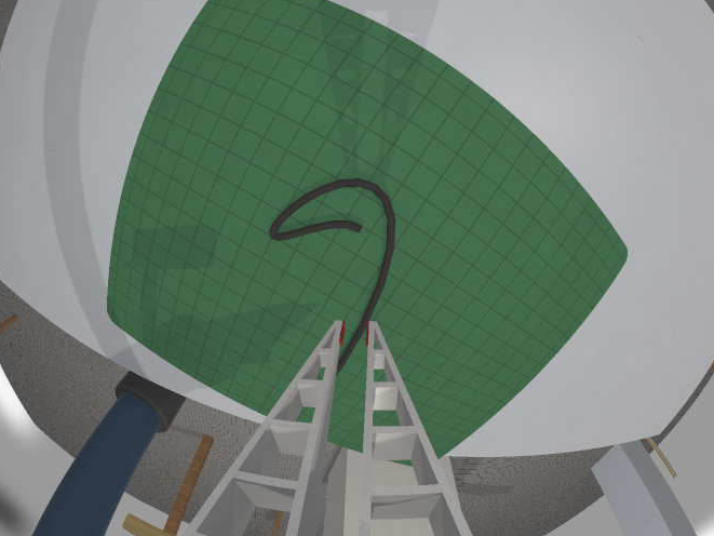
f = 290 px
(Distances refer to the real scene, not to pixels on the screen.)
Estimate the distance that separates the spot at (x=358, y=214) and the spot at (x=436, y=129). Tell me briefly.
~8 centimetres
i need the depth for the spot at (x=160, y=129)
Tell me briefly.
17.3 centimetres from the camera.
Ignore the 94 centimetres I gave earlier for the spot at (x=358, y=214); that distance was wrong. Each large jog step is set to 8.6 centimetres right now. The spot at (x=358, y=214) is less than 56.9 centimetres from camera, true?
yes
